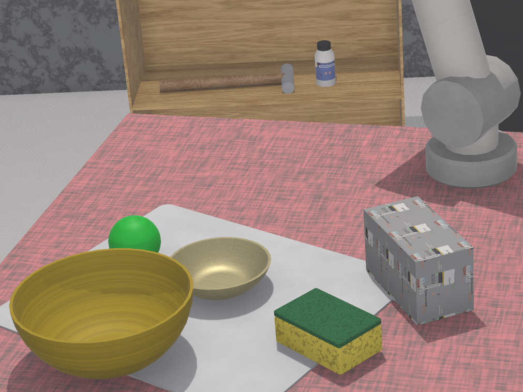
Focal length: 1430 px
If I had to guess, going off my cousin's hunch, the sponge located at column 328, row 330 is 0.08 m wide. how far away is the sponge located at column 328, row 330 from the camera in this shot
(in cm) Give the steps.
Physical span ~ 6.8 cm
Edge pixels: (313, 360), (342, 300)
Span in the image = sqrt((342 - 313)**2 + (360 - 300)**2) = 67 px
Depth = focal length * physical span / span in the image = 1430 * 6.8 / 67 = 145.1 cm
